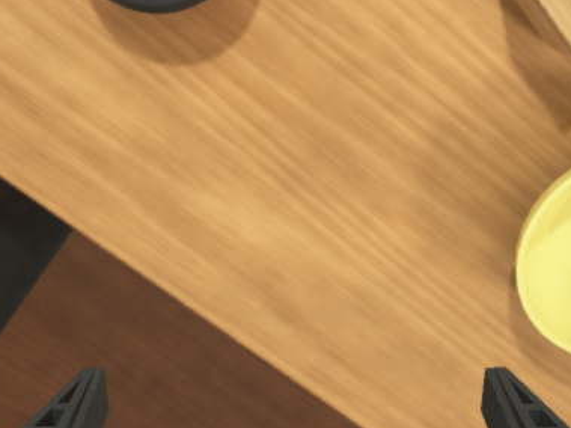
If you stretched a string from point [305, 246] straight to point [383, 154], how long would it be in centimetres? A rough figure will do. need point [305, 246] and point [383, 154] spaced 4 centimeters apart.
7
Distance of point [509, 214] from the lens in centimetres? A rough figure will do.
41
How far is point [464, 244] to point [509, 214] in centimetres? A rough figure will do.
3
